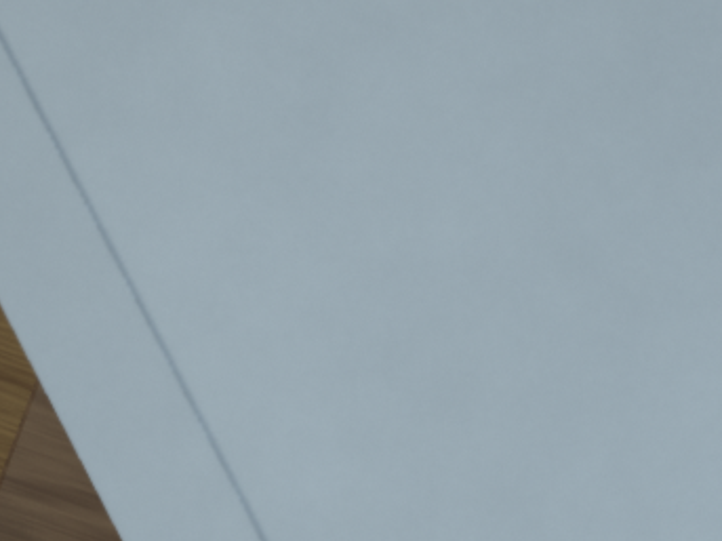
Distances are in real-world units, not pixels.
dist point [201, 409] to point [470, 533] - 32 mm
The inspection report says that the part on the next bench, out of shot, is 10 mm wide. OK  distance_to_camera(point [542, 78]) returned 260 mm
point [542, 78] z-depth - 260 mm
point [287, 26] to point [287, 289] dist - 31 mm
